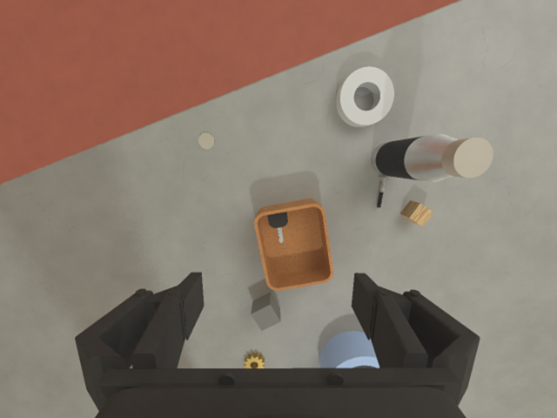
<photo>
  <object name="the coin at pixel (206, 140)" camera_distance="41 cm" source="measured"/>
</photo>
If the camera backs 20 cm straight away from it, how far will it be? 61 cm
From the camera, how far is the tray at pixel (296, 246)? about 45.3 cm
